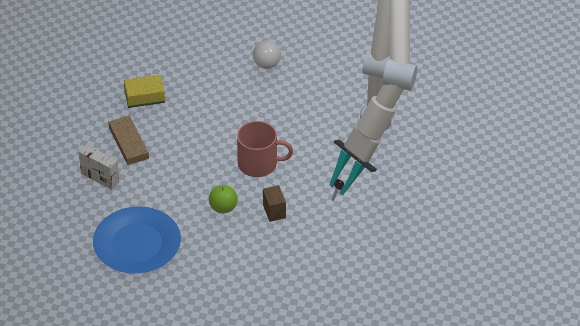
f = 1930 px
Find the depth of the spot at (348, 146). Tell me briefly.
The spot at (348, 146) sits 4.08 m from the camera.
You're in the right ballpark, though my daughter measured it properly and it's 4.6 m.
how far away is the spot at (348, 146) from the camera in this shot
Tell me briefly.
Along the camera's viewing axis, the spot at (348, 146) is 4.6 m out.
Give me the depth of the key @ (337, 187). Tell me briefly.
The key @ (337, 187) is at a depth of 4.64 m.
